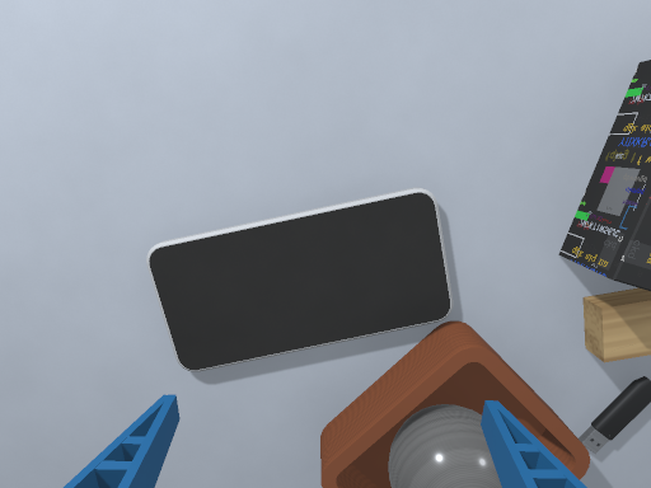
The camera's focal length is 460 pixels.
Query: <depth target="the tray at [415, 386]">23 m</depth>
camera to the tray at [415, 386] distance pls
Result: 23 m can't be right. It looks like about 22.9 cm.
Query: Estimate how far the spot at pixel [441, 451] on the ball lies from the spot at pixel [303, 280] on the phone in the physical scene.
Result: roughly 10.5 cm
